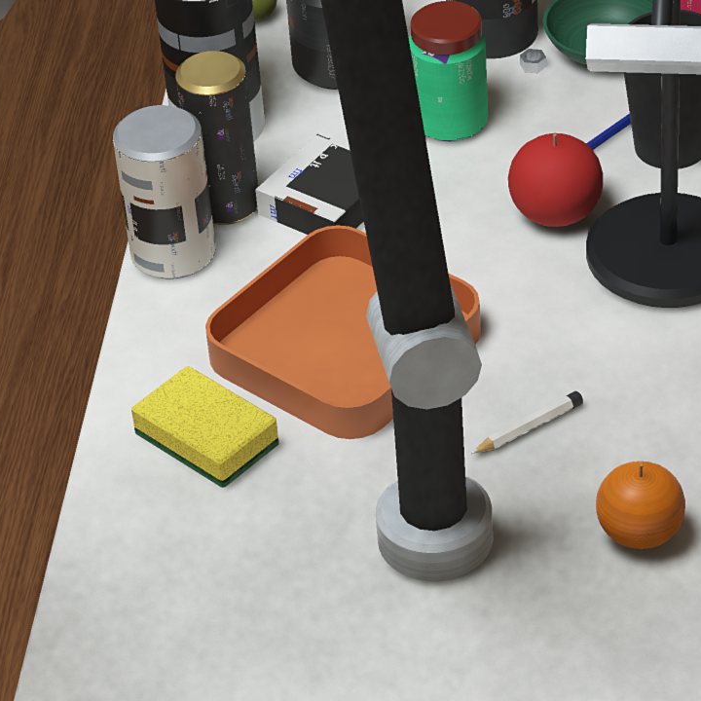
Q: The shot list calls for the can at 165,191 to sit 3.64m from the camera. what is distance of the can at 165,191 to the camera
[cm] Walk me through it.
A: Actual size ≈ 6.5 cm
Endpoints: (122, 197), (208, 186)
Apparent size = √((208 − 122)² + (197 − 186)²) = 87 px
Focal length ≈ 2790 px
Depth = focal length × actual size / apparent size = 2790 × 6.5 / 87 = 208.4 cm
